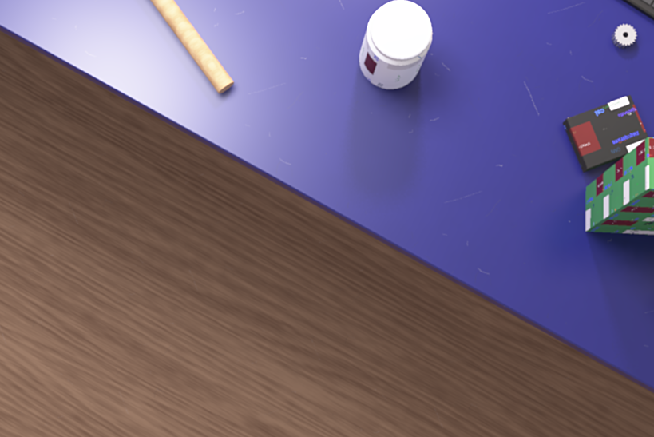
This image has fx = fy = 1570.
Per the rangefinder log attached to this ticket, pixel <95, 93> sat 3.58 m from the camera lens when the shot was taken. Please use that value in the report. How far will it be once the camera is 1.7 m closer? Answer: 1.88 m.
